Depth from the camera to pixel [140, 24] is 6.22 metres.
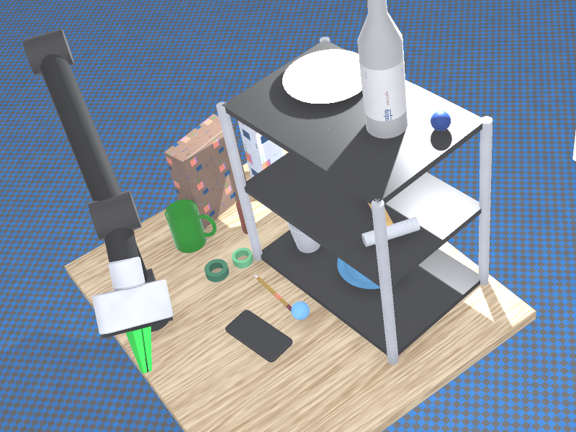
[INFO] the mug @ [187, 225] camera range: 2.71 metres
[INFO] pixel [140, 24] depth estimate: 6.22 metres
